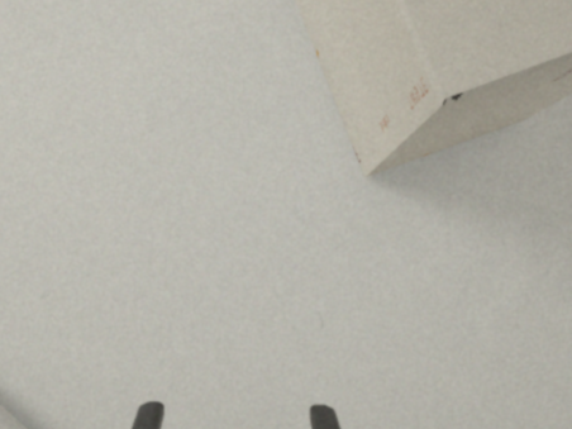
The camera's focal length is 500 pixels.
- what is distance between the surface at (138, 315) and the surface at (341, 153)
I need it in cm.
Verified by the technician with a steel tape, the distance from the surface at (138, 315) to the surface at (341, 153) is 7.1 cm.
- 7.1 cm.
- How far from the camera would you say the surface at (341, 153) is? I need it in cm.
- About 13.7 cm.
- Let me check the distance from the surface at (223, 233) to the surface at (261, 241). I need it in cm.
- About 1.1 cm.
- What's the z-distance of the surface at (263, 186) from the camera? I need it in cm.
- About 13.7 cm.
